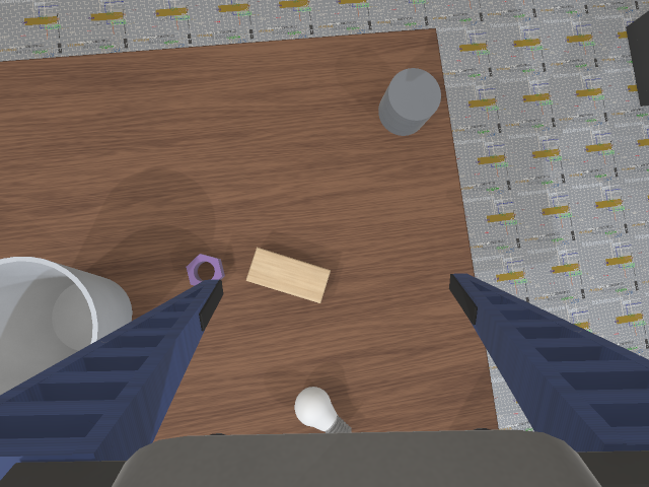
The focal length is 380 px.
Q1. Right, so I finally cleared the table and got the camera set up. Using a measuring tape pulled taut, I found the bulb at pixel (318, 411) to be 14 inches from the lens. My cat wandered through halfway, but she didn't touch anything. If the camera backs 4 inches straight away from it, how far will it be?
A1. 18 inches

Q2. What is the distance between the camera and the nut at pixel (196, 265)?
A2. 14.7 inches

